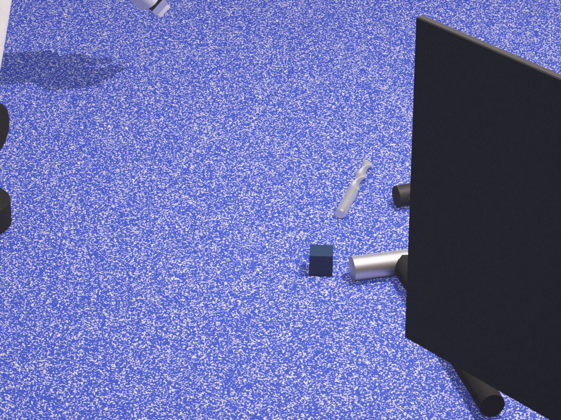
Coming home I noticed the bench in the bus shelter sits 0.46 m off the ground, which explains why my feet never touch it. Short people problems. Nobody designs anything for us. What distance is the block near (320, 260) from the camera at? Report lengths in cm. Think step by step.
Real size ≈ 2.4 cm
Edges: (309, 260), (332, 260)
Size in the image = 332 - 309 = 23 px
Focal length ≈ 2240 px
Depth = focal length × real size / size in the image = 2240 × 2.4 / 23 = 233.7 cm
